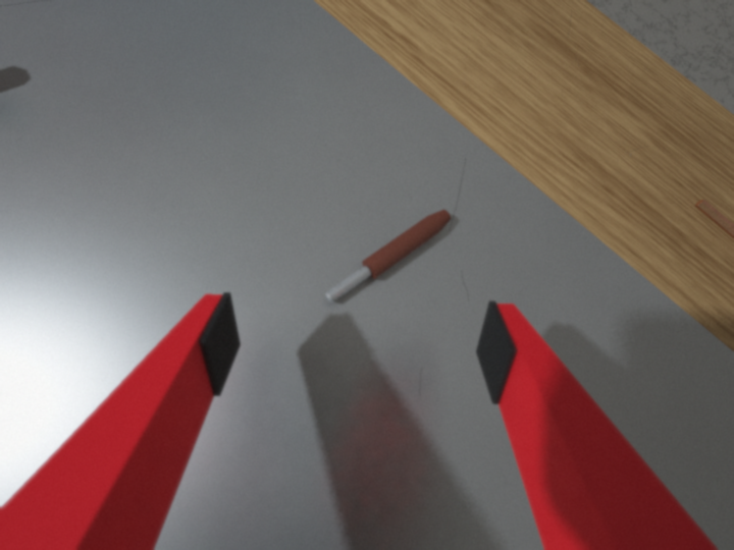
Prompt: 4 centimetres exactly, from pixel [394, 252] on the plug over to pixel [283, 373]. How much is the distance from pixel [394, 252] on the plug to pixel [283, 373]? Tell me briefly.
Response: Taking depth into account, pixel [394, 252] on the plug and pixel [283, 373] are 4 centimetres apart.

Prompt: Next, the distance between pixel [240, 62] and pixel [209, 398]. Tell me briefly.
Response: Measured in 3D, the distance from pixel [240, 62] to pixel [209, 398] is 10 centimetres.

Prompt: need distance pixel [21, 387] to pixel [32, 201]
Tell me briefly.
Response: From pixel [21, 387] to pixel [32, 201] it is 4 centimetres.

